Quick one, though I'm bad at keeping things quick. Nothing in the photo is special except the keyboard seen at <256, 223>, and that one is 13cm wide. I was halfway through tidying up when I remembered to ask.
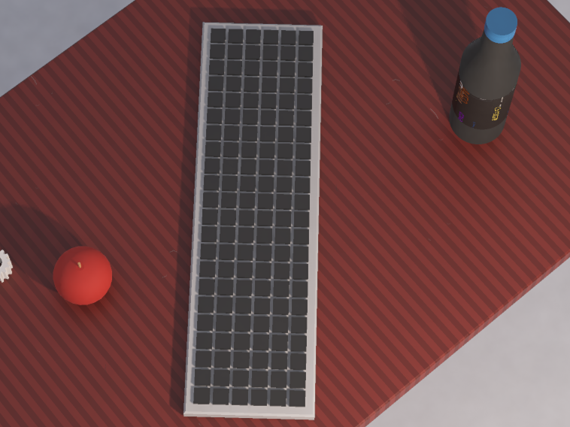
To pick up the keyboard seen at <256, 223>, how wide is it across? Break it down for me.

Physical size = 13.0 cm (from the question)
There's nothing to calculate: the width is 13.0 cm.
